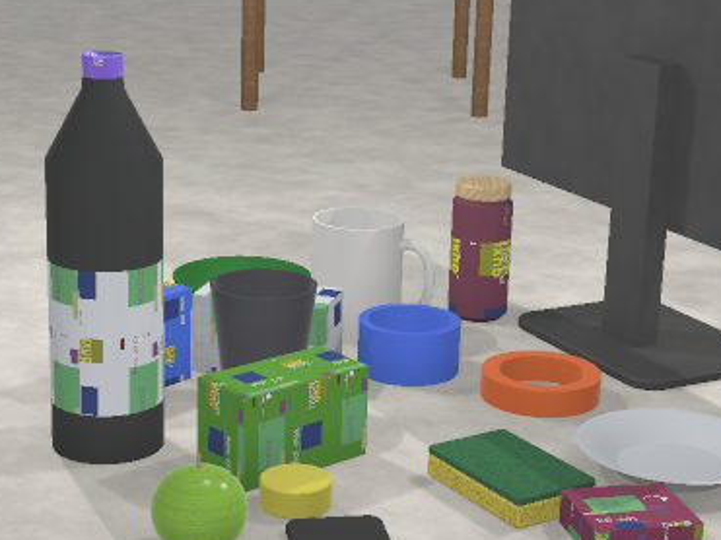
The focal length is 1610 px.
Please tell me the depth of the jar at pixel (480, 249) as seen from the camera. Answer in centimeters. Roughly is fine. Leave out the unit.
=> 159
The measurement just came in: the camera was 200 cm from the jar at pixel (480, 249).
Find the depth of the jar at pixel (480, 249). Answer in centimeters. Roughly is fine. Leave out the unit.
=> 200
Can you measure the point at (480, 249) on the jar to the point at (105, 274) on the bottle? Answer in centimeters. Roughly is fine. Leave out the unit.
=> 62
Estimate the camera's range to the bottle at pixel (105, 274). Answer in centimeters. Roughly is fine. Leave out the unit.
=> 152
